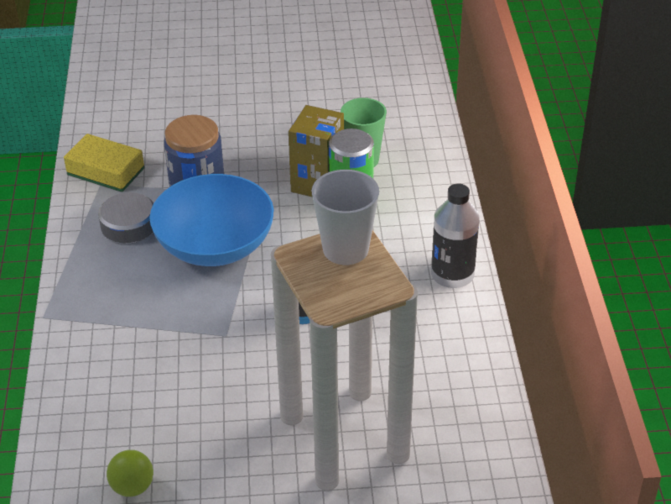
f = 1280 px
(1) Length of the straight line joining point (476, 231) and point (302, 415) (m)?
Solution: 0.36 metres
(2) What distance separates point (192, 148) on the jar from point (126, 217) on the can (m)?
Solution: 0.14 metres
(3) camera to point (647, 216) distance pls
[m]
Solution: 2.96 metres
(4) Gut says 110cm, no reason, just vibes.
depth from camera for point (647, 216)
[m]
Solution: 2.96 metres
